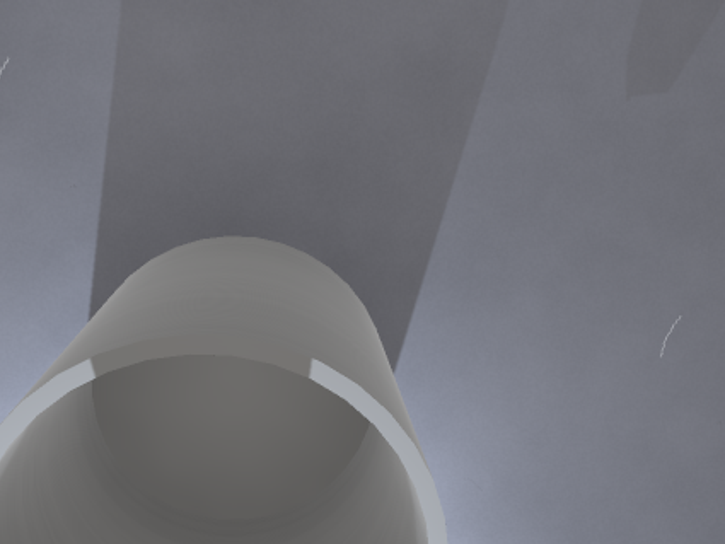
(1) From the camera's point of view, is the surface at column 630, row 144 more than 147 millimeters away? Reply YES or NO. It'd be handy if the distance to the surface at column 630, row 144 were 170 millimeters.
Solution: YES
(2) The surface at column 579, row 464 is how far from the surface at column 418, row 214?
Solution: Looks like 81 millimeters.
